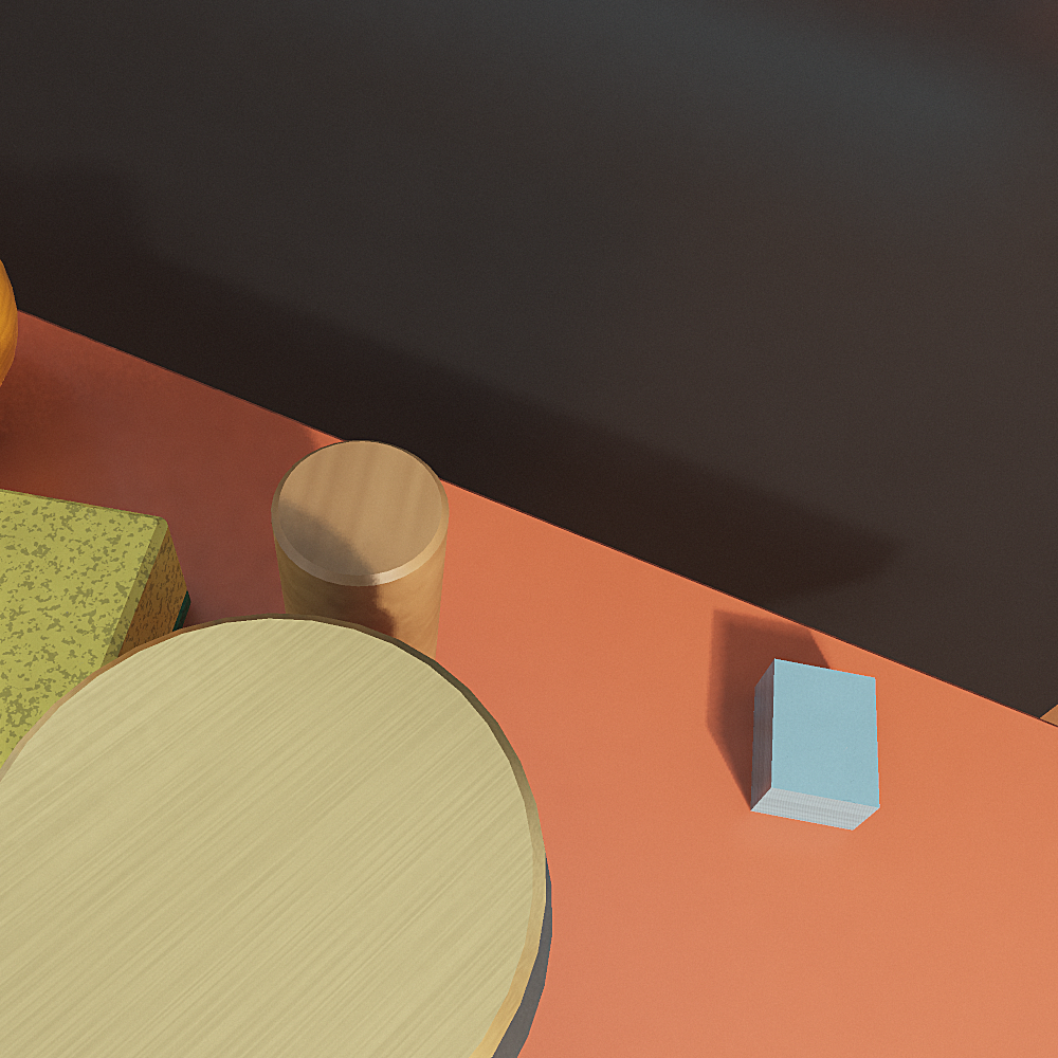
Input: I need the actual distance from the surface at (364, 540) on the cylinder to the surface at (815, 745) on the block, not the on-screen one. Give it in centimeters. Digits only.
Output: 13.2
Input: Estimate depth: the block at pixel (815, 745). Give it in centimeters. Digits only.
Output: 26.6
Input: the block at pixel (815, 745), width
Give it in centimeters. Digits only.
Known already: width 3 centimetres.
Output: 3
